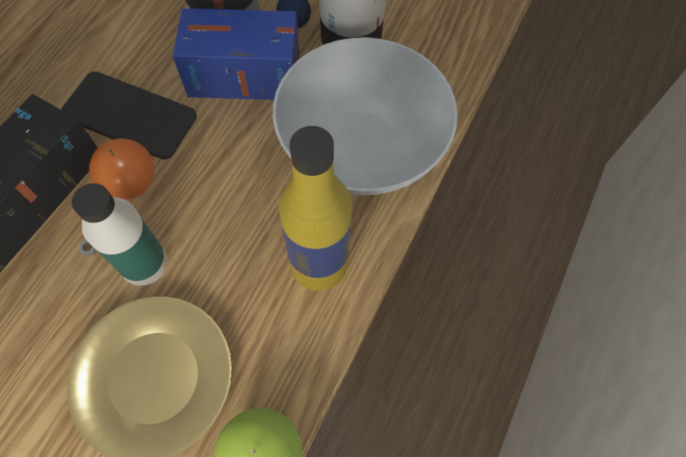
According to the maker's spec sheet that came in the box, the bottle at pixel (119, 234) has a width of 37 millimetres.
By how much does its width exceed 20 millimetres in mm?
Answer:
17 millimetres
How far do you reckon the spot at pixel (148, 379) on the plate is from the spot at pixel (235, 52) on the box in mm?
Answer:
275 millimetres
